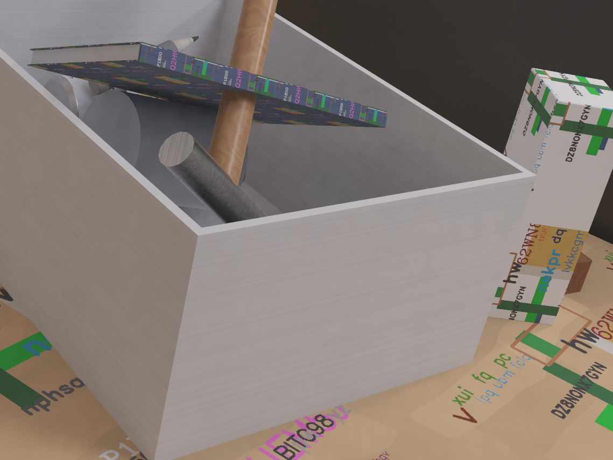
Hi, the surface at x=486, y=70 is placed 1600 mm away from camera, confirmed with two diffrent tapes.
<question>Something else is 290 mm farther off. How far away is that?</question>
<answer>1890 mm</answer>
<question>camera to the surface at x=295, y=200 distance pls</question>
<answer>Roughly 1380 mm</answer>
